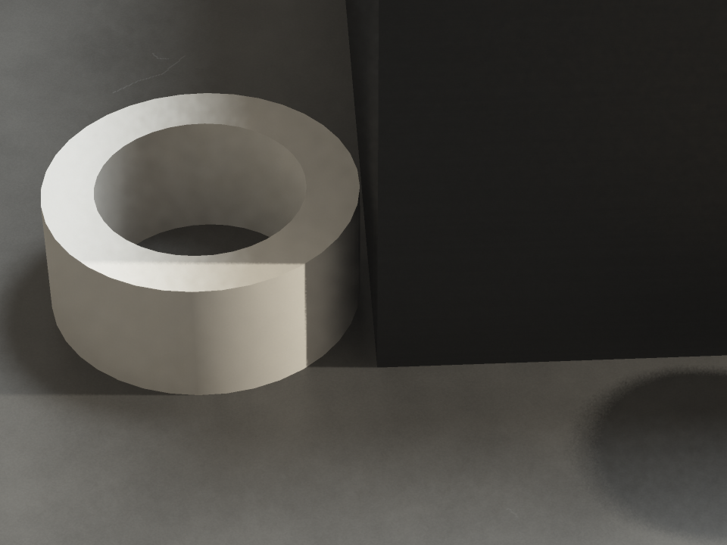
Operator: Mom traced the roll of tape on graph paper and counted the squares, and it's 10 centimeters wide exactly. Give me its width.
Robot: 10 centimeters
